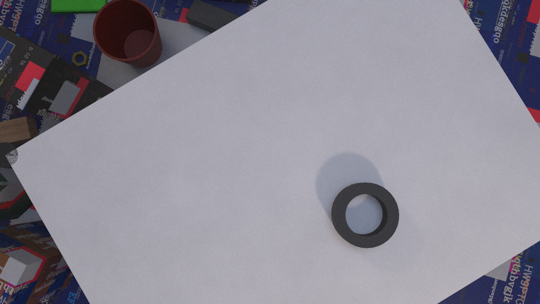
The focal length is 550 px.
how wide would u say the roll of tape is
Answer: 5.1 centimetres.
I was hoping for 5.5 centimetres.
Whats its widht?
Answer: 5.1 centimetres.
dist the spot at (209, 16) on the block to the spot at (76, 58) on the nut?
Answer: 19.5 centimetres.
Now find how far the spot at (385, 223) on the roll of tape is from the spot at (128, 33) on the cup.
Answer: 49.8 centimetres.
